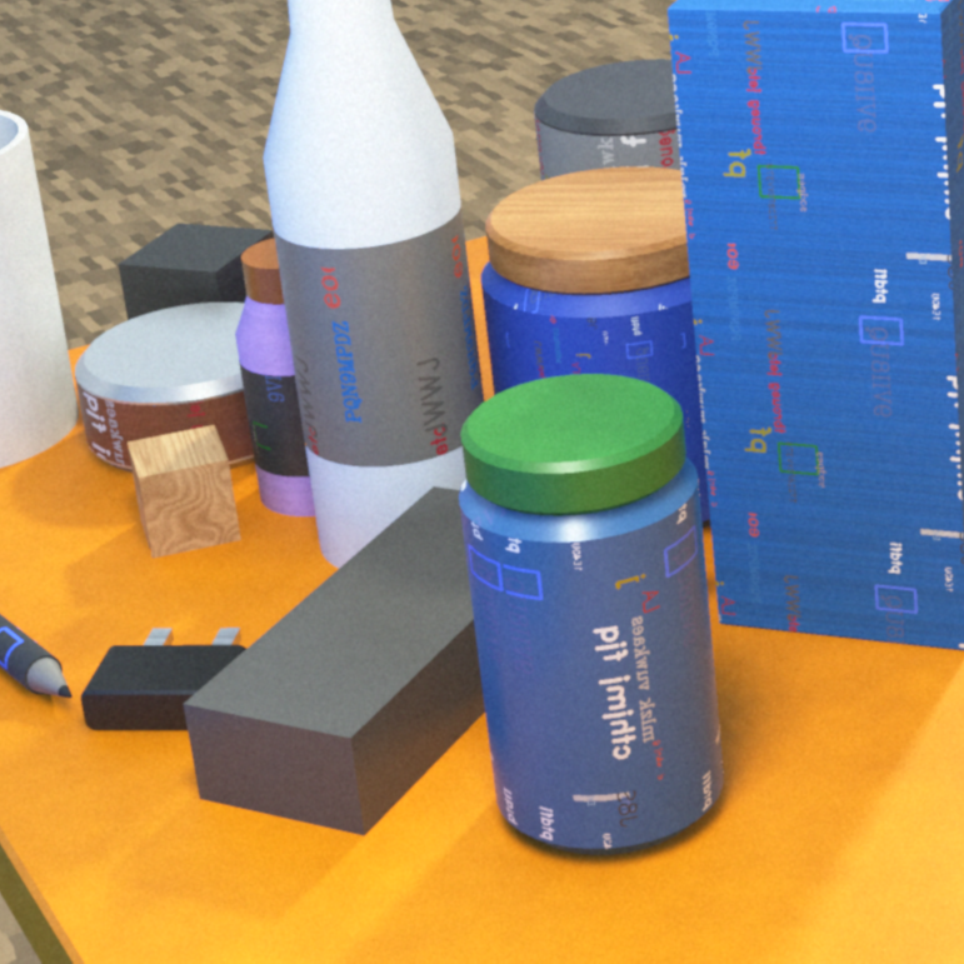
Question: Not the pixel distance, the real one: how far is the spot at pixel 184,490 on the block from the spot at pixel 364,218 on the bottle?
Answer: 131 millimeters

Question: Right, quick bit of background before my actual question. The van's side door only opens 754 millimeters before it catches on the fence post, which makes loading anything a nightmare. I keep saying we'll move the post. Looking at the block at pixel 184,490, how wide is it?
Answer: 31 millimeters

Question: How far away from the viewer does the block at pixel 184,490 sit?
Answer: 919 millimeters

